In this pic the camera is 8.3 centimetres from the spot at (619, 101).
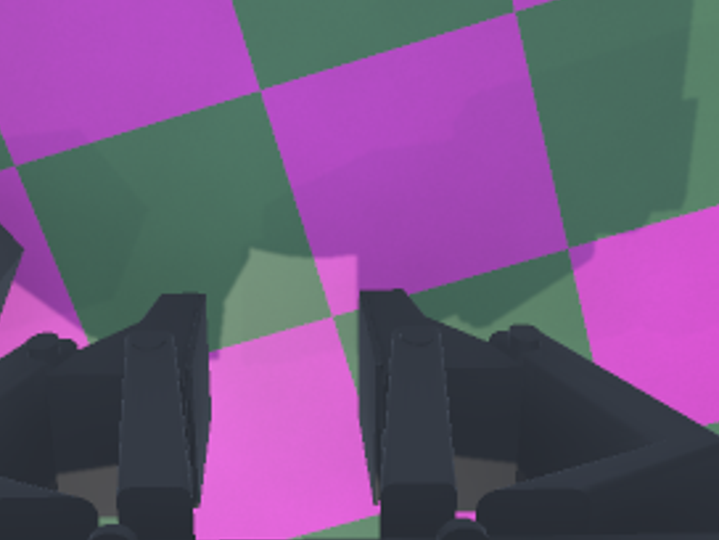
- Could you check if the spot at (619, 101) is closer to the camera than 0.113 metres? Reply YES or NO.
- YES
